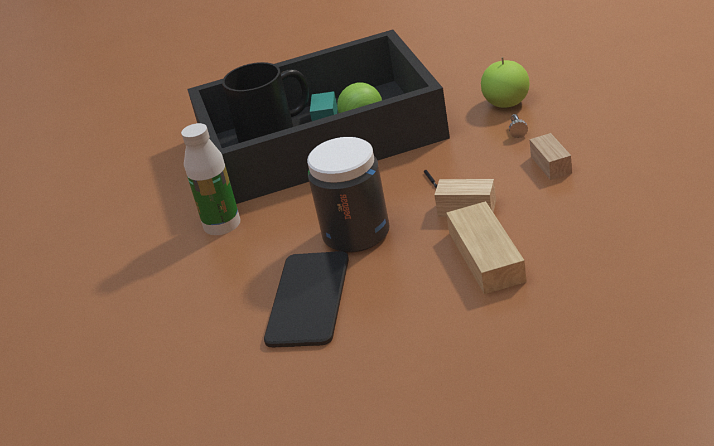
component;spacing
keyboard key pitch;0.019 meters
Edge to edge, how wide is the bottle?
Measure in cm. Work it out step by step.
Depth ≈ 126.3 cm
Edge pixels: (189, 184), (227, 173)
Size in the image = √((227 − 189)² + (184 − 173)²) = 40 px
Focal length ≈ 1070 px
Actual size = depth × size in the image ÷ focal length = 126.3 × 40 ÷ 1070 = 4.7 cm
